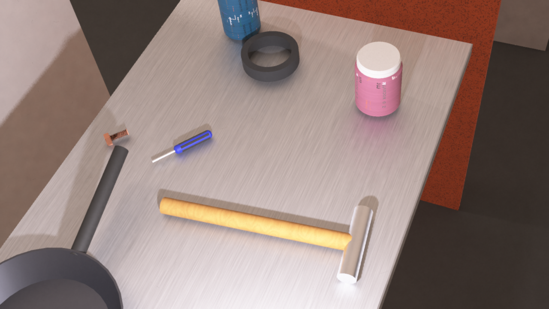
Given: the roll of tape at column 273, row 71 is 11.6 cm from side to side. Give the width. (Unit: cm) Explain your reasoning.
Real size = 11.6 cm (from the question)
There's nothing to calculate: the width is 11.6 cm.
